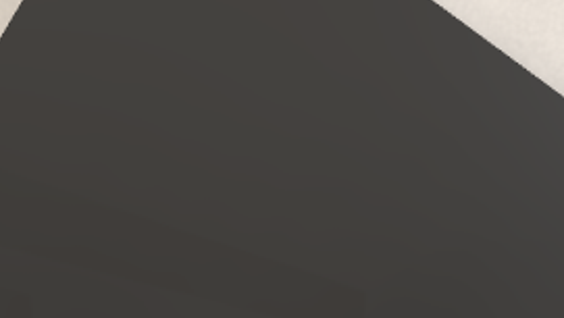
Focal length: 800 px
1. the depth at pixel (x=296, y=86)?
Approx. 105 mm
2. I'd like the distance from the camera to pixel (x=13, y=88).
Approx. 104 mm
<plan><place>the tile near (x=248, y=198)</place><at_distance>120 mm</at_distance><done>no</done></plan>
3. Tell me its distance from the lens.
Approx. 111 mm
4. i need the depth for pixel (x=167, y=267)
Approx. 115 mm
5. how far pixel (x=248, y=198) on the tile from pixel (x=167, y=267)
Approx. 16 mm
